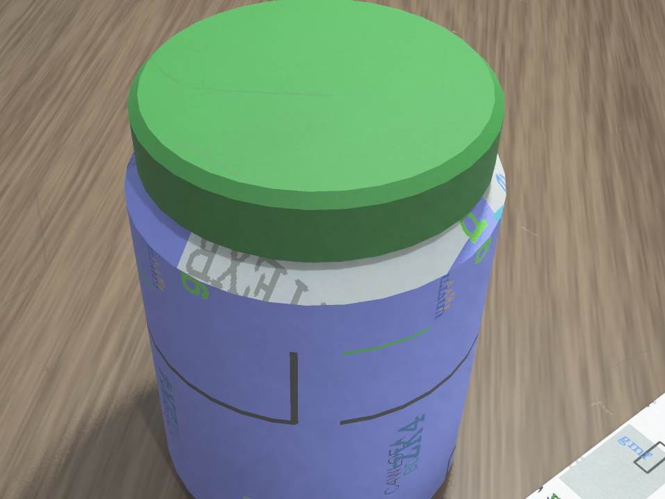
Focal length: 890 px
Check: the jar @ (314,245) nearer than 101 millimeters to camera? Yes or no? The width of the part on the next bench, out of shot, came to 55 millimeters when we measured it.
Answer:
No
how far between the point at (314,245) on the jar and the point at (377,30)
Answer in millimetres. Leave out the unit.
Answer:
54
